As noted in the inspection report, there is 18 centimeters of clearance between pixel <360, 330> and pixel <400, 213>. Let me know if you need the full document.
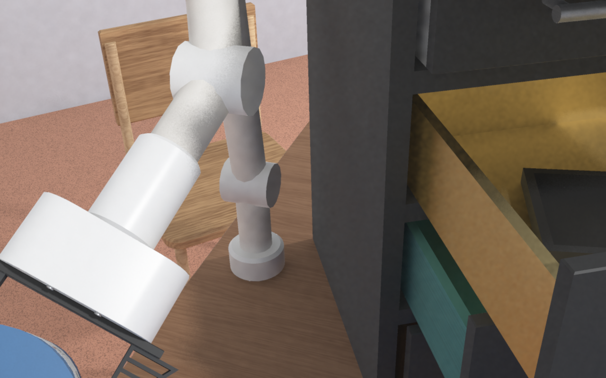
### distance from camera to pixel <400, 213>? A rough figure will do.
52 centimeters

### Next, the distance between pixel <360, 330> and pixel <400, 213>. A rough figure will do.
18 centimeters

